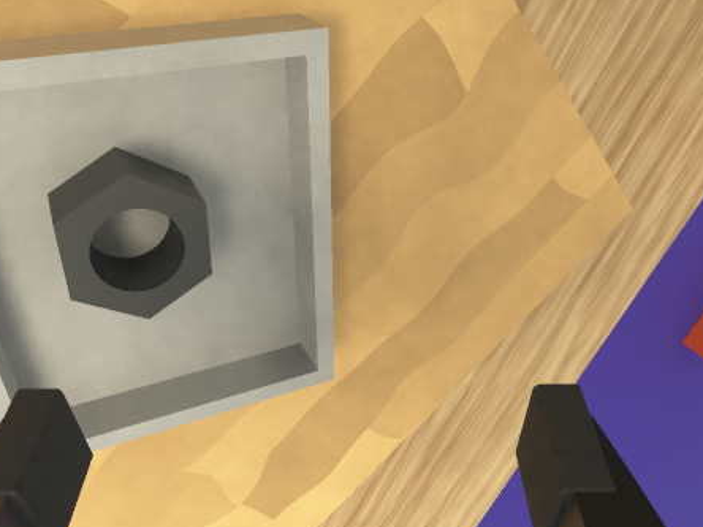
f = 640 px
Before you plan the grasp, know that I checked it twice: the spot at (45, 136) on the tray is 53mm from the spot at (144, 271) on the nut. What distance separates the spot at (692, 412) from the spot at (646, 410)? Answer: Roughly 340mm.
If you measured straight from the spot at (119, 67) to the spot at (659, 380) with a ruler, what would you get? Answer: Roughly 2706mm.
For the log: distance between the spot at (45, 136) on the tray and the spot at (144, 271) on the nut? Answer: 53mm.
